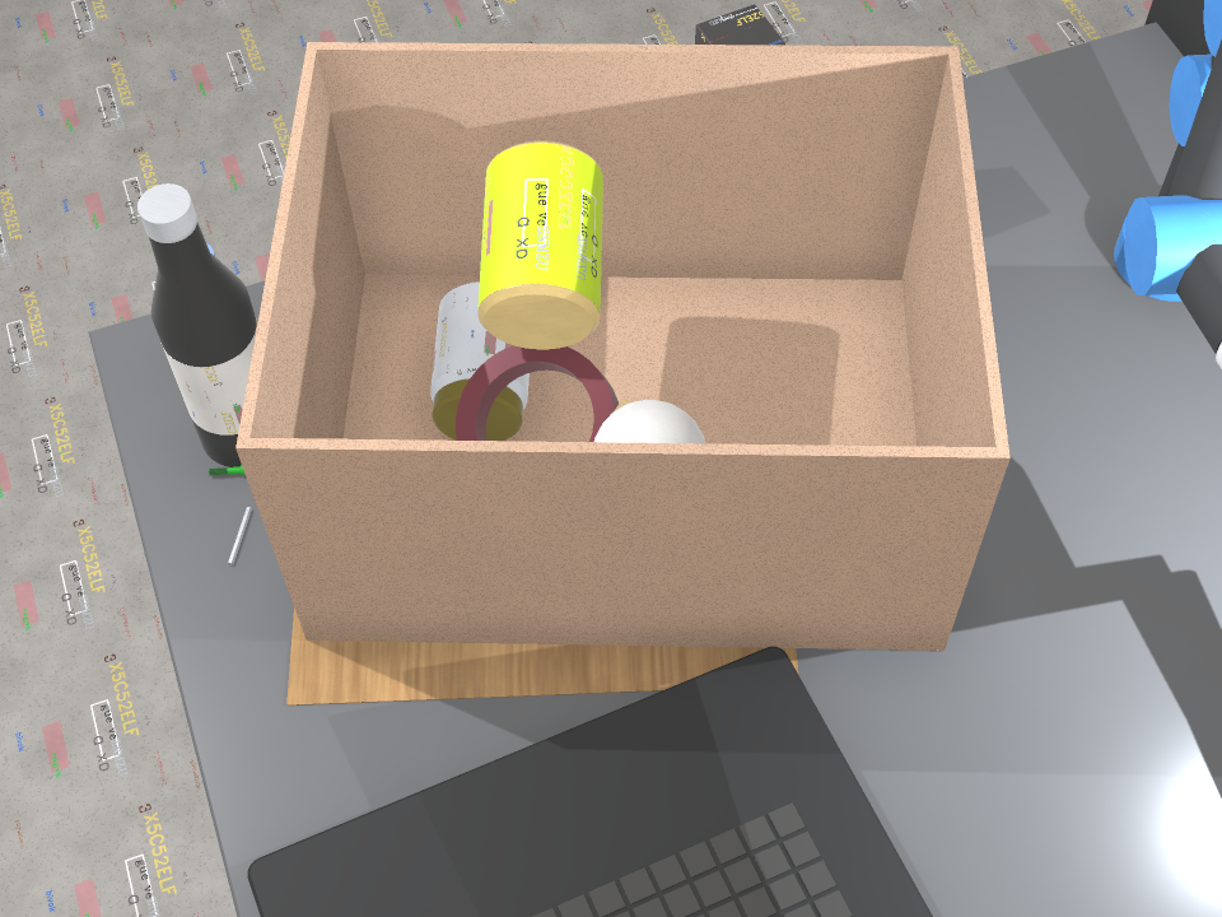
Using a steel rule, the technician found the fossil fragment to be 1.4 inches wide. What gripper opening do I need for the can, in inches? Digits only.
2.8
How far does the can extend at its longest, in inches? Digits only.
5
